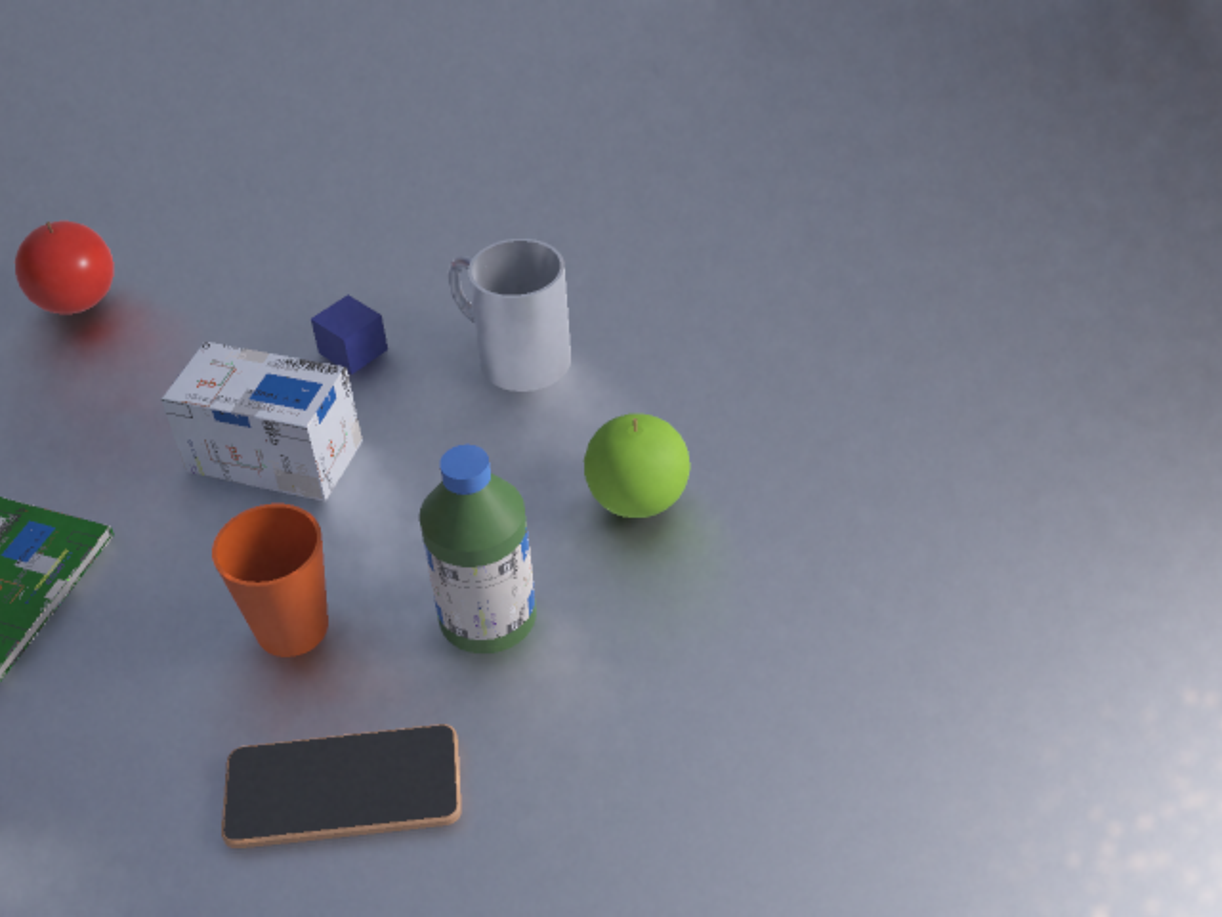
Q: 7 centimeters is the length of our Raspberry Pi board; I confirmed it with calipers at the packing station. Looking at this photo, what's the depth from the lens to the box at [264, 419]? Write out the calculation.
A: True span ~ 14.8 cm
Edge pixels: (163, 397), (361, 440)
Apparent span = sqrt((361 - 163)**2 + (440 - 397)**2) = 203 px
Focal length ~ 1470 px
Depth = focal length * true span / apparent span = 1470 * 14.8 / 203 = 107.2 cm
